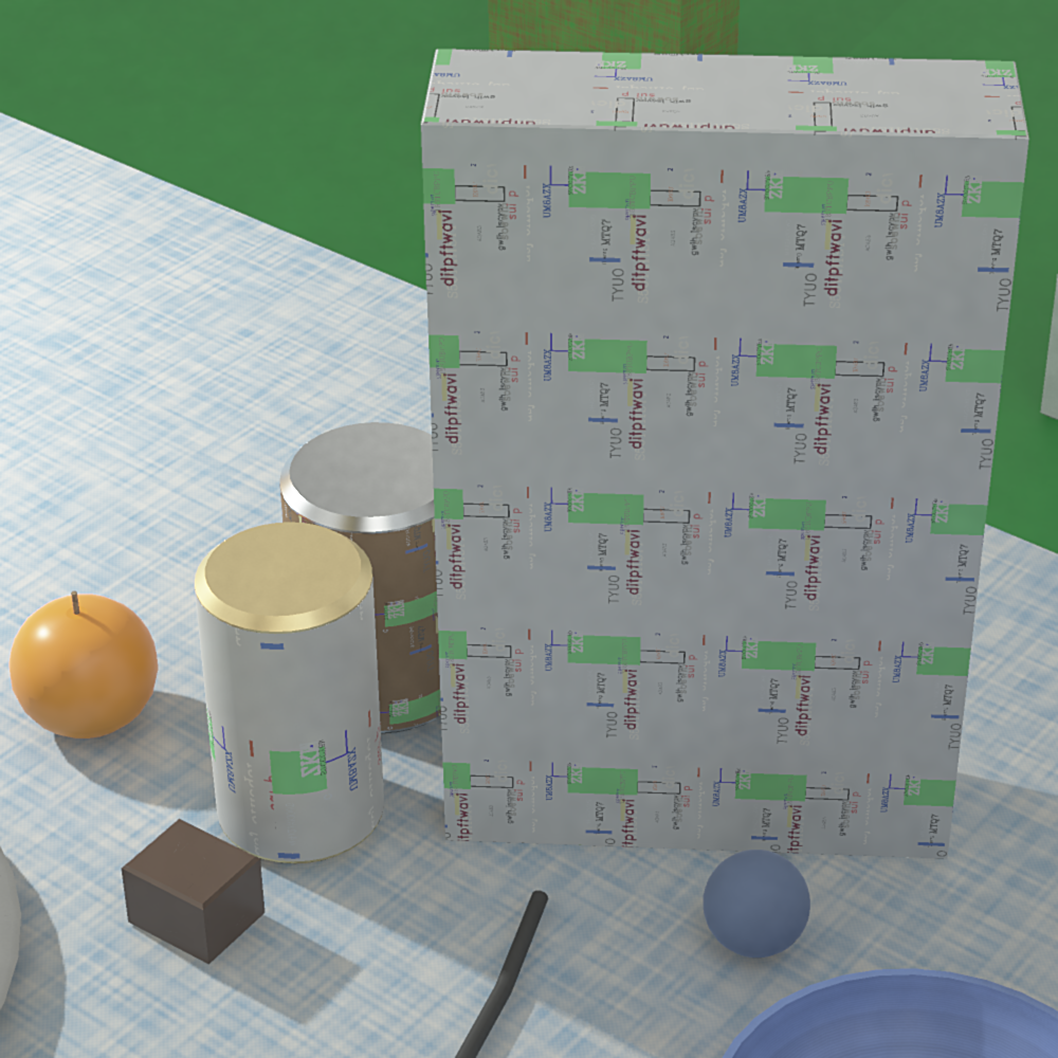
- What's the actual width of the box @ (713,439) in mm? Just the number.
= 195
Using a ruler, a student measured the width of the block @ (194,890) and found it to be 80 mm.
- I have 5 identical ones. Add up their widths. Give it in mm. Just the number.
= 400
